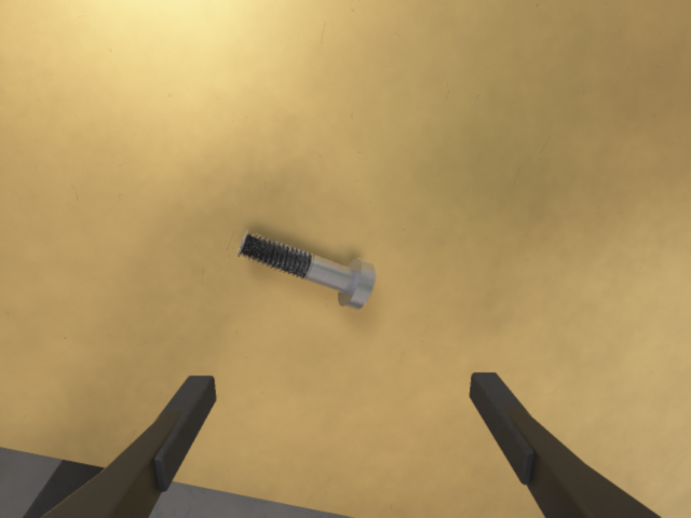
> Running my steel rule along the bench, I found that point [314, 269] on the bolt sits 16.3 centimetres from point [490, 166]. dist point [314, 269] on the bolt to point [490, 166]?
16.3 centimetres.
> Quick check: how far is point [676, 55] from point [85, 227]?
46.5 centimetres.
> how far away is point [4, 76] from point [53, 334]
16.2 centimetres.
